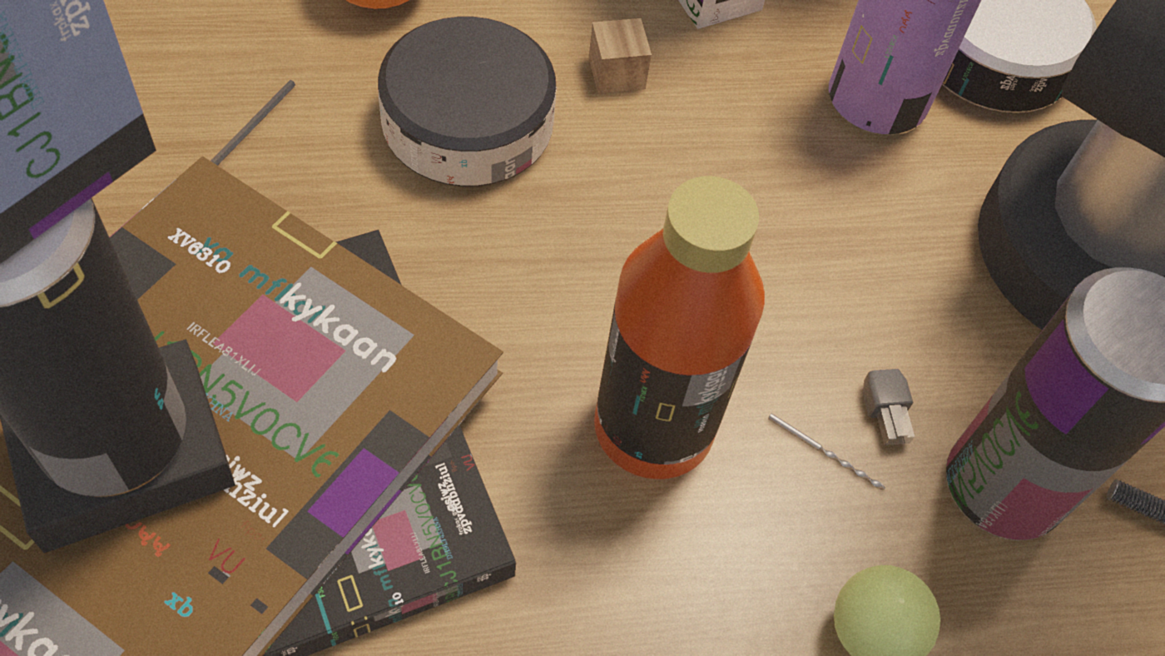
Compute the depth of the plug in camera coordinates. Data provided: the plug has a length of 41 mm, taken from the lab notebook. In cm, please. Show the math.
Real size = 4.1 cm (given)
Endpoints: (886, 370), (891, 444)
Apparent size = √((891 - 886)² + (444 - 370)²) = 74 px
Focal length ≈ 1220 px
Depth = focal length · real size / apparent size = 1220 · 4.1 / 74 = 67.6 cm
